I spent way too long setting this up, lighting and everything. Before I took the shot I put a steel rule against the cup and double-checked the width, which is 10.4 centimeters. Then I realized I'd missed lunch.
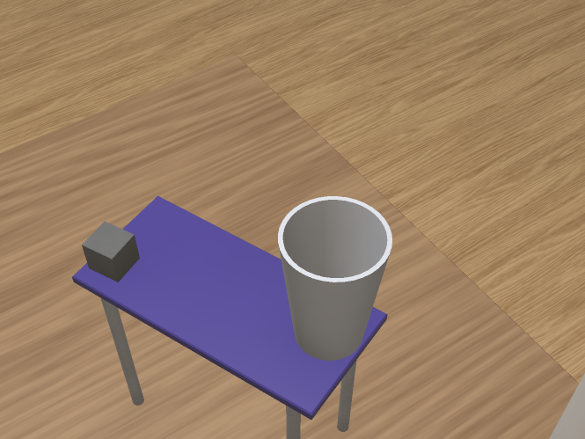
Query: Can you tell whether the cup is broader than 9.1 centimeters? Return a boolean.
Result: True
